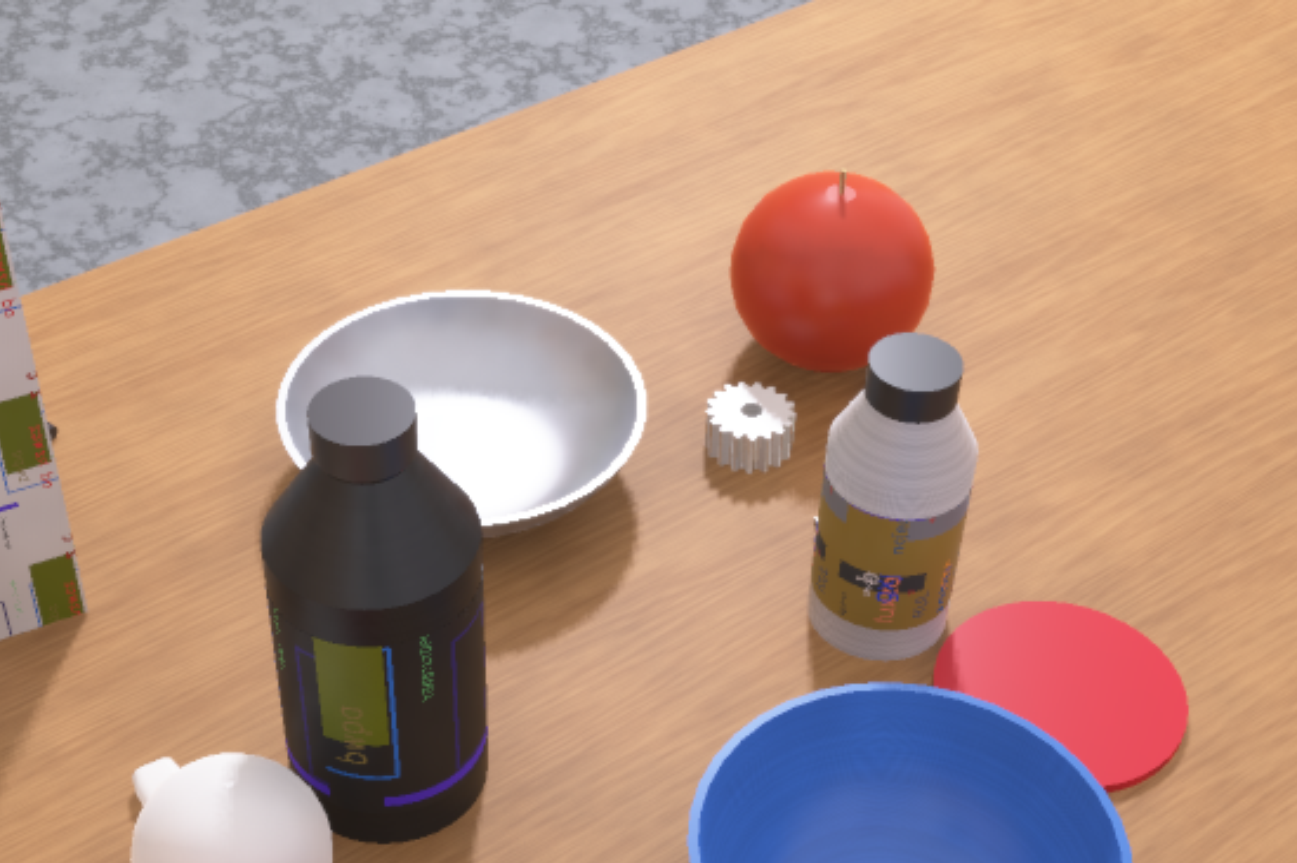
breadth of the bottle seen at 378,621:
61 millimeters
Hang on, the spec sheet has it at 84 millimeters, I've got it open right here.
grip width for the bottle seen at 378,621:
84 millimeters
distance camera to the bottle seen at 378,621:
796 millimeters
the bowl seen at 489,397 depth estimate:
1100 millimeters
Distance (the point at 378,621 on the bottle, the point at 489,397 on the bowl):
325 millimeters
